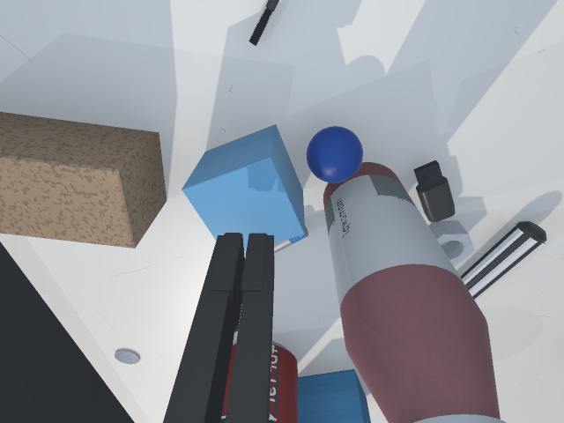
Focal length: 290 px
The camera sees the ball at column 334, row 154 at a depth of 13.3 centimetres.
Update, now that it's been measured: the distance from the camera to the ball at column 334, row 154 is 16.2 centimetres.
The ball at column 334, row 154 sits 16.2 centimetres from the camera.
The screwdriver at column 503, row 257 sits 22 centimetres from the camera.
